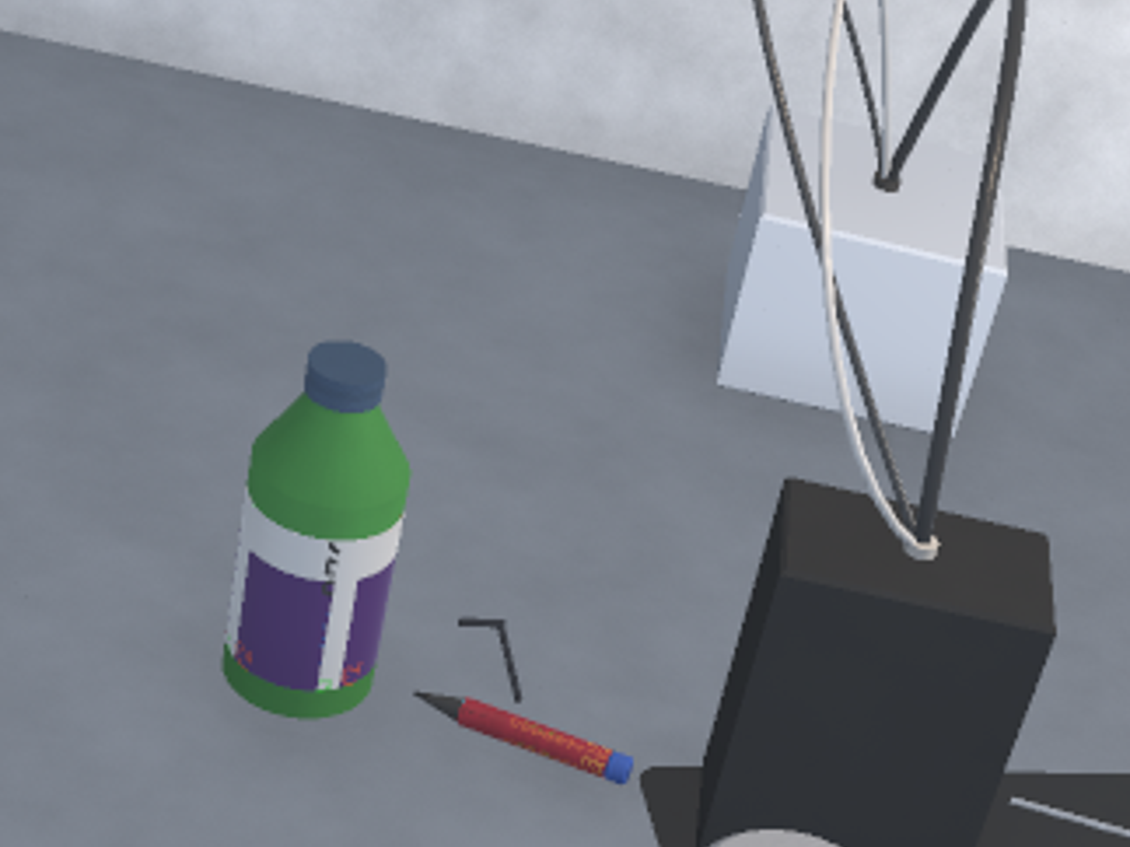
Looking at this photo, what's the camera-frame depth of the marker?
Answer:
about 1.104m
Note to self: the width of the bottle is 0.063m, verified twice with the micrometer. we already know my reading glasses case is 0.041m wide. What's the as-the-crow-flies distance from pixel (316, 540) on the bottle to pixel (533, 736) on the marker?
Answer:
about 0.132m
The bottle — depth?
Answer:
about 1.079m
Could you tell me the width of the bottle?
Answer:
0.063m
